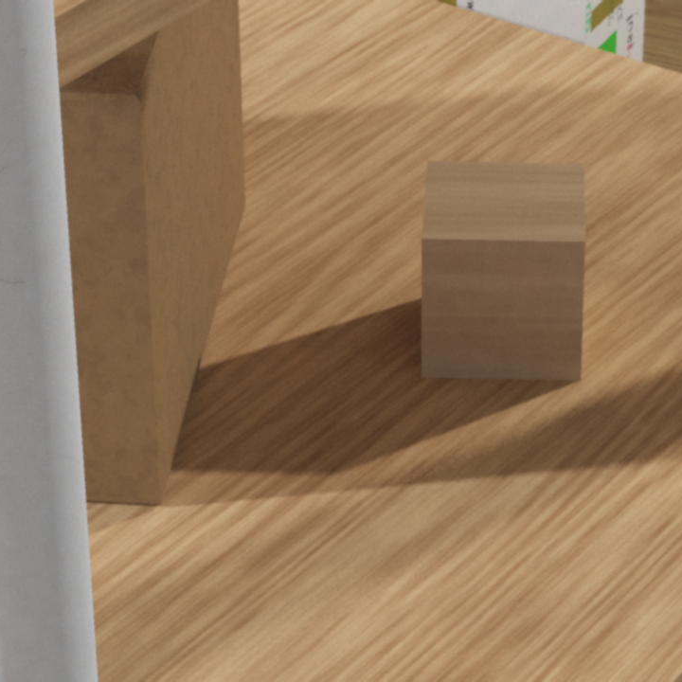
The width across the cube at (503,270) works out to 3 centimeters.
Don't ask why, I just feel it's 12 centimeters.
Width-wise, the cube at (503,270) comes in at 3 centimeters.
